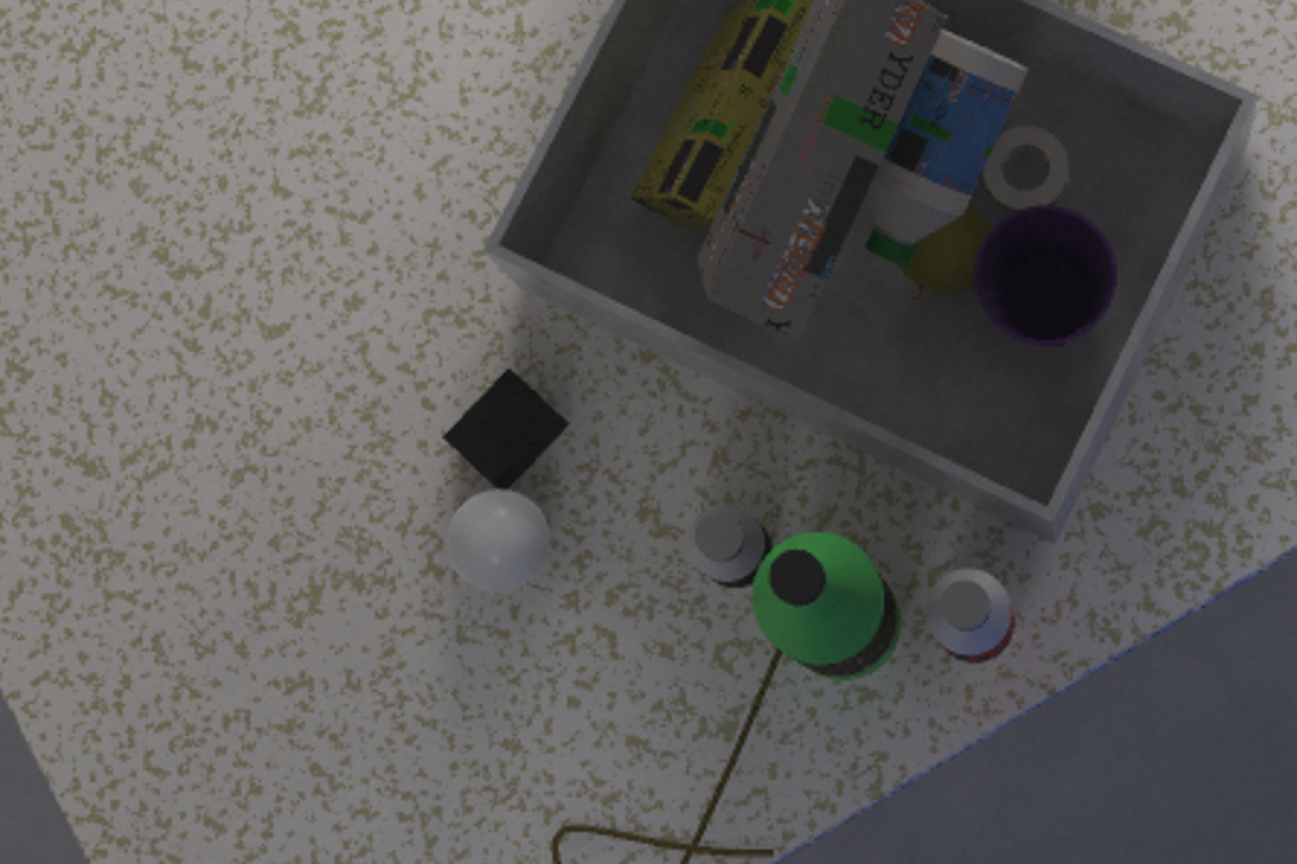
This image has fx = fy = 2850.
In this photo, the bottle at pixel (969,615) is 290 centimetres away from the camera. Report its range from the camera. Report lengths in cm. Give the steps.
Depth ≈ 290.0 cm (as stated)
There's nothing to calculate: the depth is 290.0 cm.
